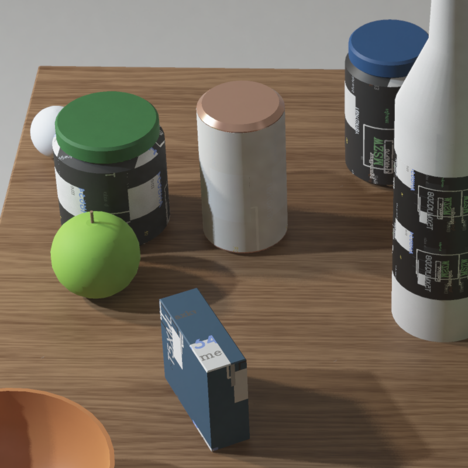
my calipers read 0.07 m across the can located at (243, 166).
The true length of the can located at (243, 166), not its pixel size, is 0.14 m.
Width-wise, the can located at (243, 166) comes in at 0.07 m.
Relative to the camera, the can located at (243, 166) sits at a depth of 1.62 m.
